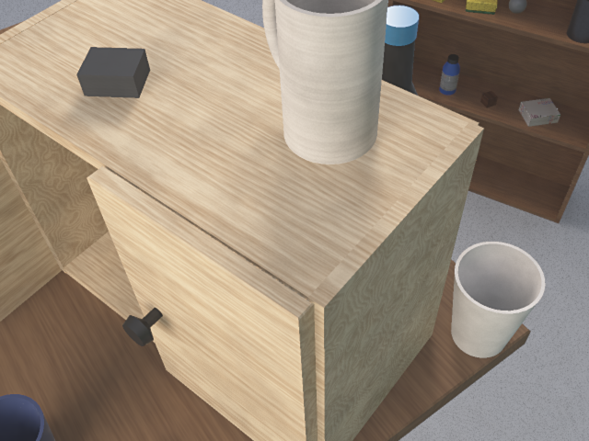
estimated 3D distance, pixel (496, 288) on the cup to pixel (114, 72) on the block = 42 cm
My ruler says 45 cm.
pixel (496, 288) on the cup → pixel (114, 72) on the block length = 45 cm
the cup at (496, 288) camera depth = 70 cm
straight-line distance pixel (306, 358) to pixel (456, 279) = 25 cm
